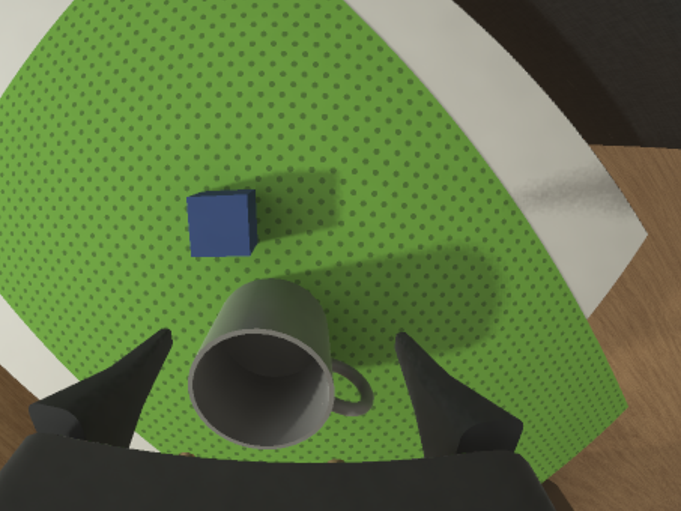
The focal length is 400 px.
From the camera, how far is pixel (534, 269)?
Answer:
12.6 inches
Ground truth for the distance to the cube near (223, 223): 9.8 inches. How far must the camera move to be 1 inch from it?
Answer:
8.8 inches
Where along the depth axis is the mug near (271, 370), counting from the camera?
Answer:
12.5 inches
